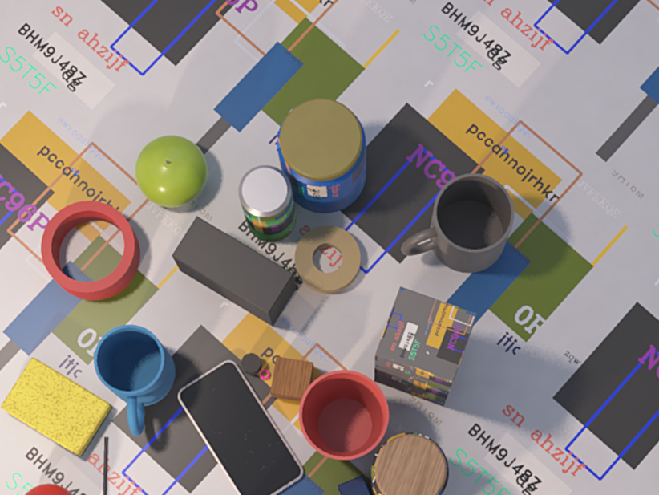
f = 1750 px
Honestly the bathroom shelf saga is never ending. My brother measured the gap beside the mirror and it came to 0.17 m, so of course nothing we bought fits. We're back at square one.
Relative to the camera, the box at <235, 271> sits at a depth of 1.78 m.
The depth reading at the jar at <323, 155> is 1.73 m.
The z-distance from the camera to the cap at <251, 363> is 1.82 m.
